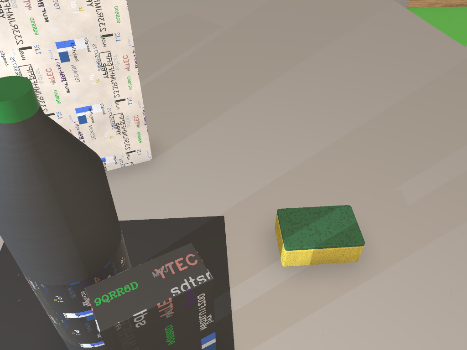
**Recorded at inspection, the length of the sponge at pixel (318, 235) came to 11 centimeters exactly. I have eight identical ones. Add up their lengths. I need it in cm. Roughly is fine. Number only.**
88

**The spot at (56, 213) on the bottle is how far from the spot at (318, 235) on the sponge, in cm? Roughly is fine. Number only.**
35

